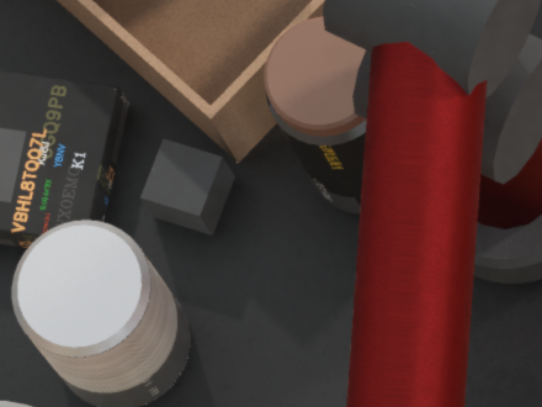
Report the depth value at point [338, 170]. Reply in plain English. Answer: Point [338, 170] has a depth from the camera of 316 centimetres.
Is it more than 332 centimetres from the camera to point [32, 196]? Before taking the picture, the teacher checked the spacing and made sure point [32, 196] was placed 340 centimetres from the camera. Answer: Yes.
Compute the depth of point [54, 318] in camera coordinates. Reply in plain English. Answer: Point [54, 318] has a depth from the camera of 328 centimetres.
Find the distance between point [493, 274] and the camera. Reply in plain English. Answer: Point [493, 274] is at a depth of 335 centimetres.
